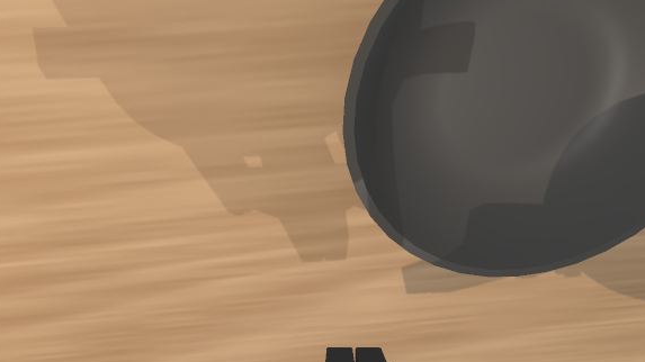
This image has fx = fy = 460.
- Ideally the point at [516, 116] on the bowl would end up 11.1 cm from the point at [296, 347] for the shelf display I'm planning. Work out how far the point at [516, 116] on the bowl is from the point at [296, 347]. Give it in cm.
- I get 12.6 cm.
